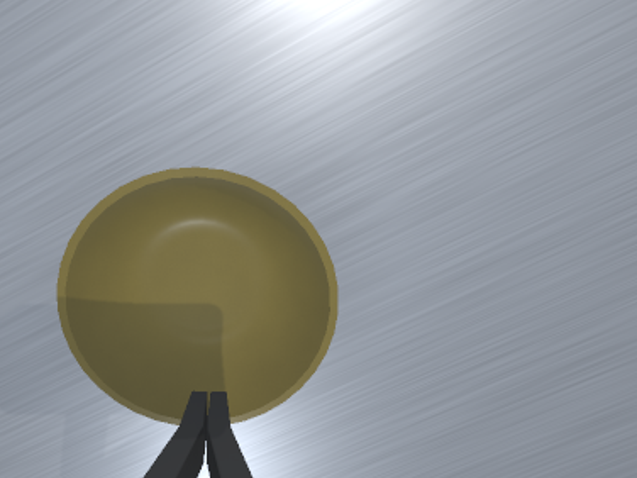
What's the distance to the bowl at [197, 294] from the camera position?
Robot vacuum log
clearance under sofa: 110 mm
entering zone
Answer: 170 mm
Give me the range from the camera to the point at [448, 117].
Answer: 176 mm
